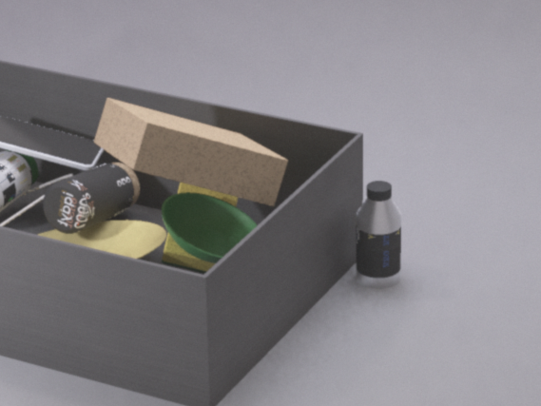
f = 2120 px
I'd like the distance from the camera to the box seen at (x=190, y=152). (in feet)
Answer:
8 feet
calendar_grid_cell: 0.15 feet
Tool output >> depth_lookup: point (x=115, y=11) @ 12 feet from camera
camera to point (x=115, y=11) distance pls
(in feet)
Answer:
12 feet
